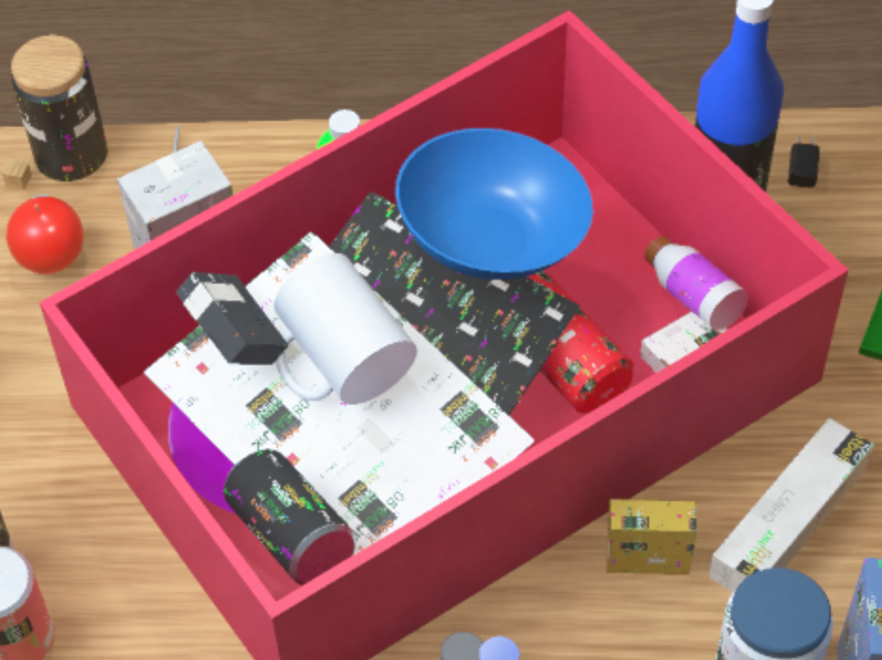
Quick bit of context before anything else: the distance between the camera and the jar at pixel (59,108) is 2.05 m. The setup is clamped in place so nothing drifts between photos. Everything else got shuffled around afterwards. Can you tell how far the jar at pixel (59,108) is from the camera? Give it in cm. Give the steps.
Distance from the camera ≈ 205.0 cm (your figure)
There's nothing to calculate: the depth is 205.0 cm.
